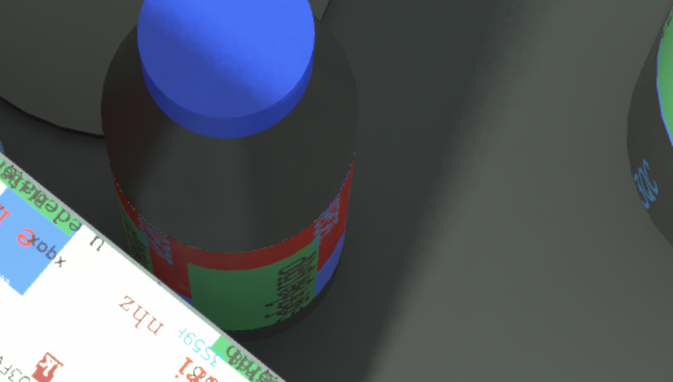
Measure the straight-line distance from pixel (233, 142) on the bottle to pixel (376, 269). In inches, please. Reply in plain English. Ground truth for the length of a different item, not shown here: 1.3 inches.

The distance from pixel (233, 142) on the bottle to pixel (376, 269) is 5 inches.

